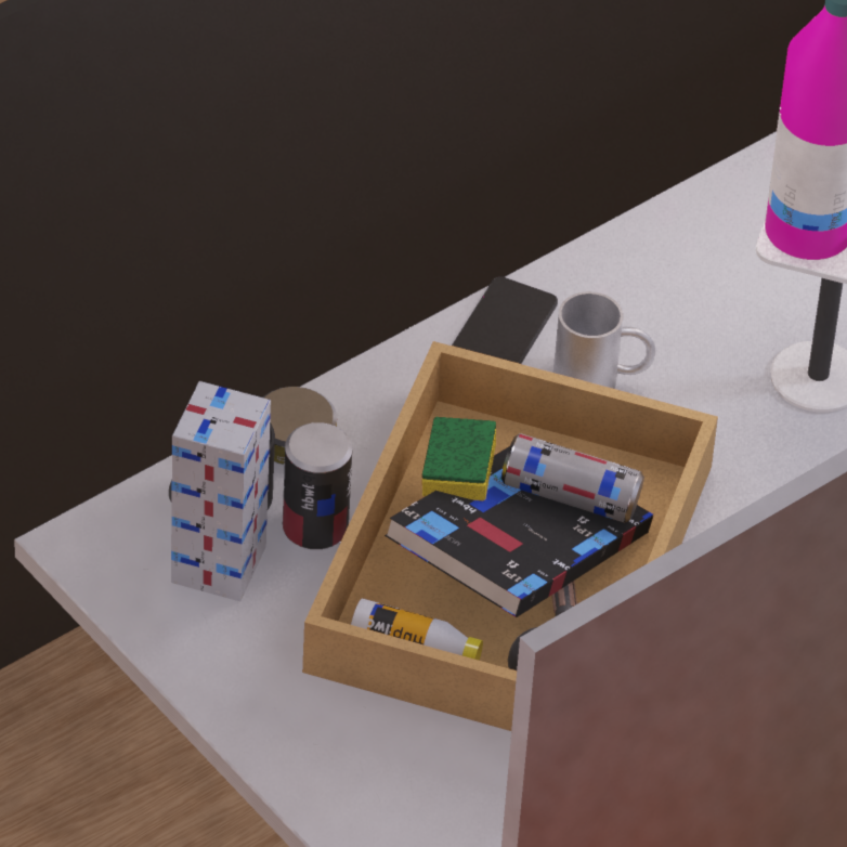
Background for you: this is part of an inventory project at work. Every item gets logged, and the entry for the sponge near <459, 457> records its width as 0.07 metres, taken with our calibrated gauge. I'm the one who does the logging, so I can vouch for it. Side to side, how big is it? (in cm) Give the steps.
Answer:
Real size = 7.0 cm (given)
There's nothing to calculate: the width is 7.0 cm.
